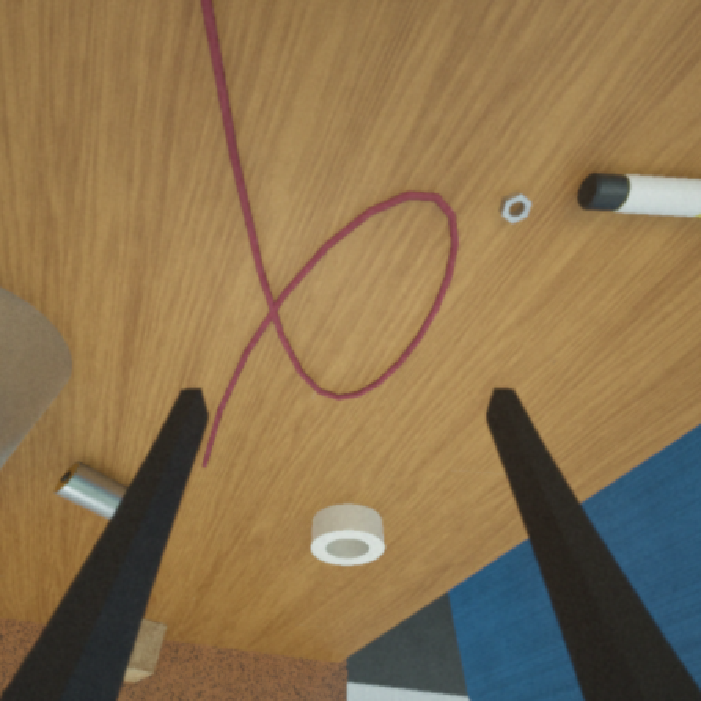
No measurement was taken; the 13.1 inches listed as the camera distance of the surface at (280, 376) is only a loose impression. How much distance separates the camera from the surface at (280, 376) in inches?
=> 8.3 inches
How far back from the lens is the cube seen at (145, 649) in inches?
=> 16.6 inches
